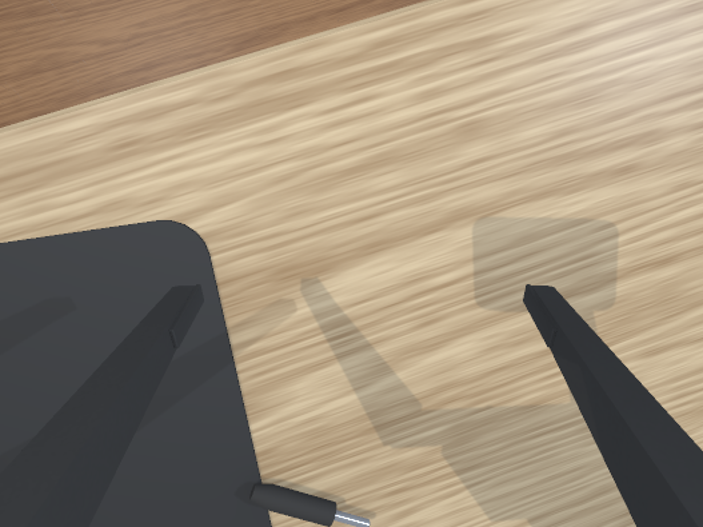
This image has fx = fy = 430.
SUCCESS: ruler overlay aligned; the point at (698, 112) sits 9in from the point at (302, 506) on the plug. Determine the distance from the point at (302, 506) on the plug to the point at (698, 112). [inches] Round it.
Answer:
9in
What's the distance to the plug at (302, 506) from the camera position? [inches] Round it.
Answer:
7in
